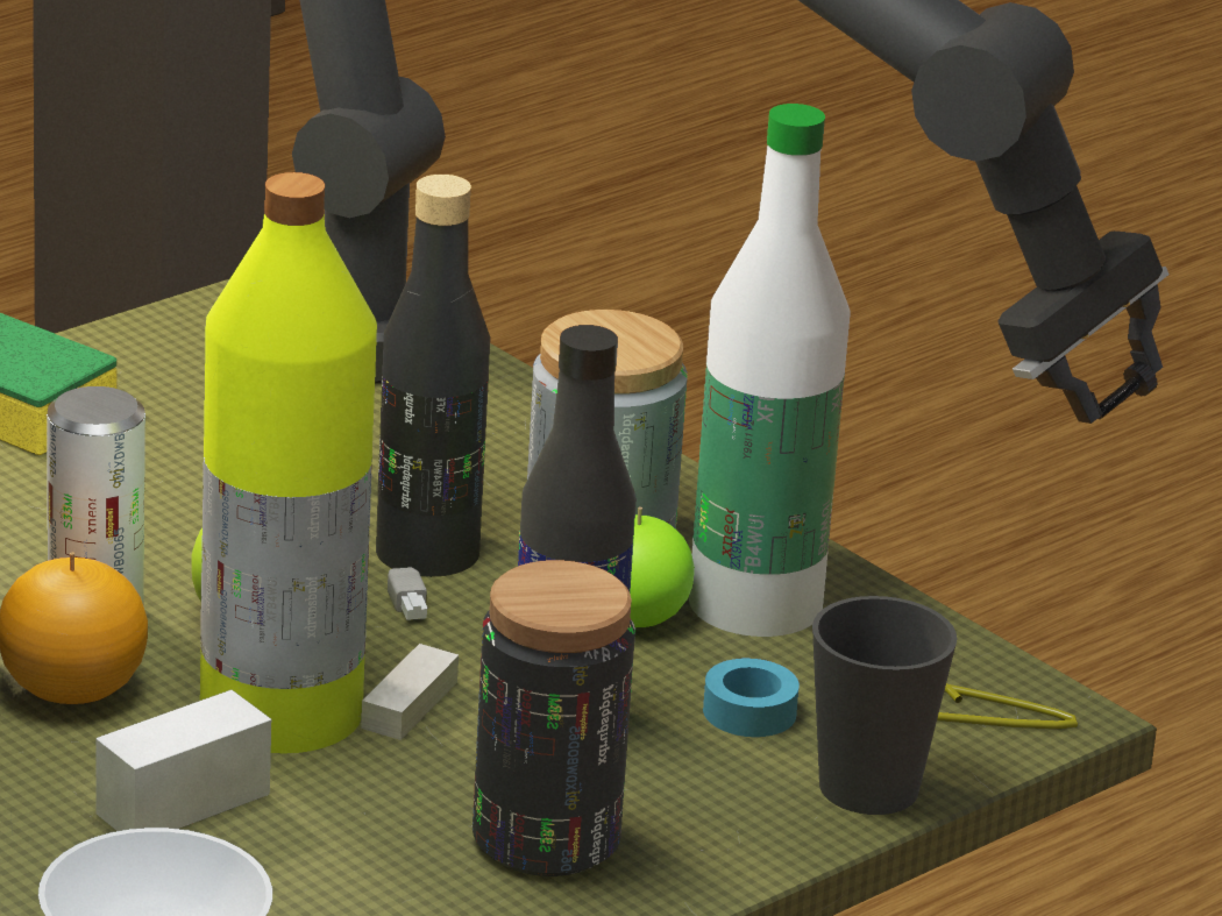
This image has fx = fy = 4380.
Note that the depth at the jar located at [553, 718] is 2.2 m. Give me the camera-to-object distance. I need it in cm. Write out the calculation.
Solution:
Distance ≈ 220.0 cm (your figure)
No estimate is needed, so the answer is 220.0 cm.
